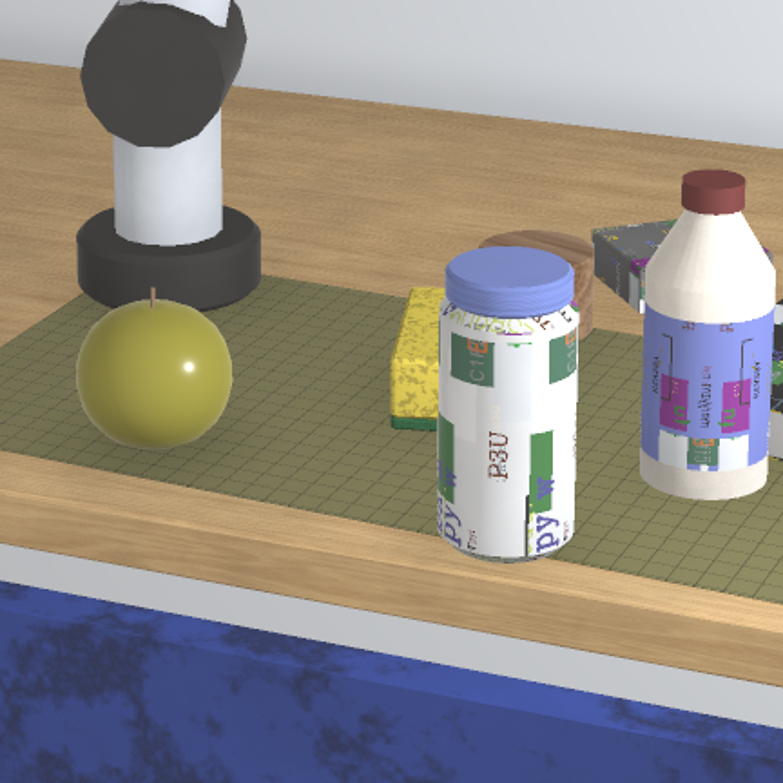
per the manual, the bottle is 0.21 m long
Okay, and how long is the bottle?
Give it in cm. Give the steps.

Physical size = 21.0 cm (from the question)
Answer: 21.0 cm
